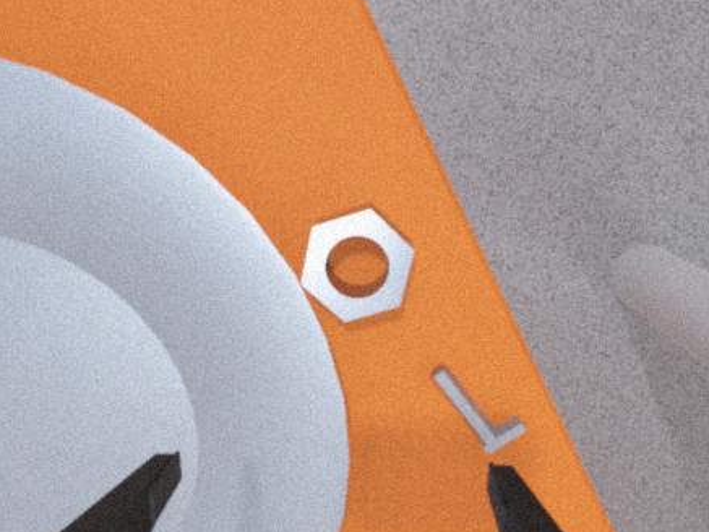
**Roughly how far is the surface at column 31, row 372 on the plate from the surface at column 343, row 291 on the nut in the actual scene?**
roughly 11.7 centimeters

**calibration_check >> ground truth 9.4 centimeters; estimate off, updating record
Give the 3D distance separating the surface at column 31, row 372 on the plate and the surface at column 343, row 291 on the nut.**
9.4 centimeters

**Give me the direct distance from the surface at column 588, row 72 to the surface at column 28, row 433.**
Straight line: 67.5 centimeters.

